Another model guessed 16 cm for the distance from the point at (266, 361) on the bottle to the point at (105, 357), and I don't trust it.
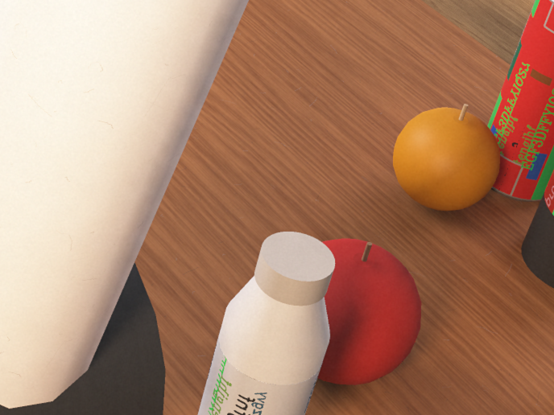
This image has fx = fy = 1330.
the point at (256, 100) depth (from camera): 84.2 cm
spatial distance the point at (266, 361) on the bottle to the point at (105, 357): 8.7 cm
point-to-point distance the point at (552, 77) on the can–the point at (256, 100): 18.7 cm
